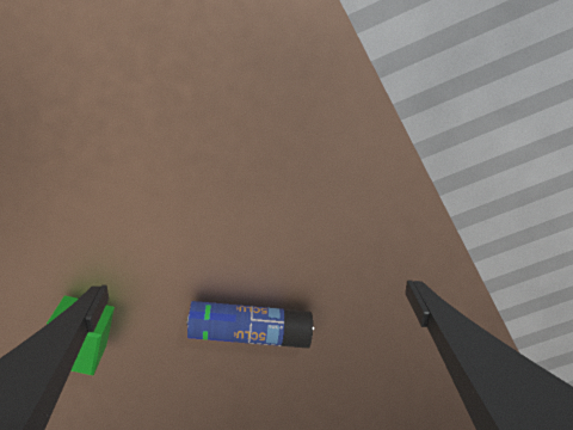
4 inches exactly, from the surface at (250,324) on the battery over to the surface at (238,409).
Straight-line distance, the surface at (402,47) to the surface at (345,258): 6 inches.
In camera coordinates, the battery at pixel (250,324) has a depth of 13 inches.
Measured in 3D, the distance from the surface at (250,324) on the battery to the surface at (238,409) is 4 inches.
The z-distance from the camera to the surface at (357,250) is 14 inches.
